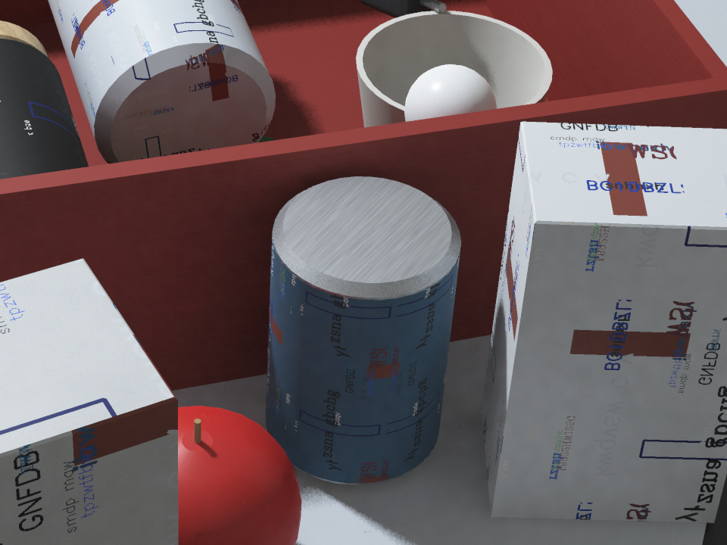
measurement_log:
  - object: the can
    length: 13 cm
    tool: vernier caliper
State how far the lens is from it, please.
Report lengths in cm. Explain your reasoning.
Actual size = 13.0 cm (from the question)
Endpoints: (339, 483), (373, 177)
Size in the image = sqrt((373 - 339)**2 + (483 - 177)**2) = 308 px
Focal length ~ 1960 px
Distance from the camera = focal length * actual size / size in the image = 1960 * 13.0 / 308 = 82.7 cm
